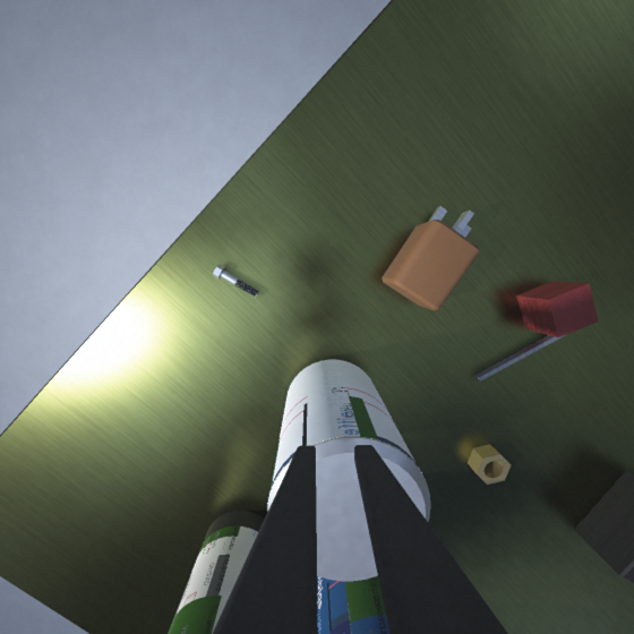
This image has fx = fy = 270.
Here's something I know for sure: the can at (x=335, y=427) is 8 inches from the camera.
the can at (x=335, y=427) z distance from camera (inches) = 8
